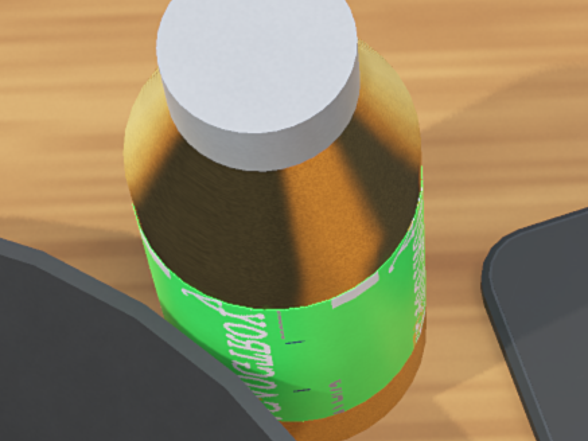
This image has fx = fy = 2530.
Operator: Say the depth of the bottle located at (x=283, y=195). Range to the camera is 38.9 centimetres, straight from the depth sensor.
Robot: 38.9 centimetres
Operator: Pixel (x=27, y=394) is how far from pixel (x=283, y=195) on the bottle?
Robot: Roughly 9 centimetres
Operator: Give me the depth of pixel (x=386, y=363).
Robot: Roughly 45.1 centimetres
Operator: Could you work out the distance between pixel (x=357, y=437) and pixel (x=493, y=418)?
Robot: Roughly 2.6 centimetres
